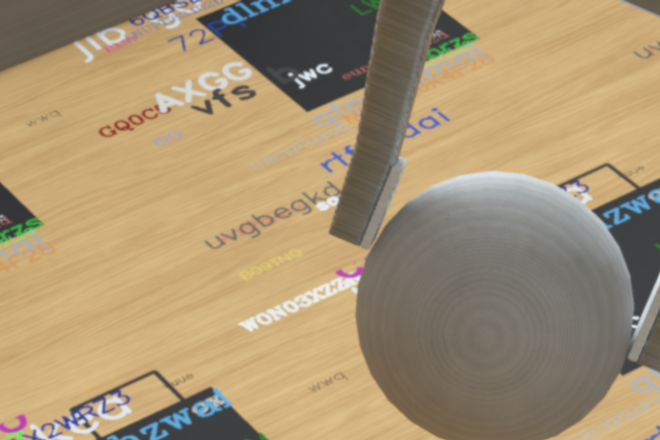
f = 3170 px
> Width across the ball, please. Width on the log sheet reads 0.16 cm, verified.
I think there's been a mix-up: it looks like 6.5 cm, not 0.16 cm.
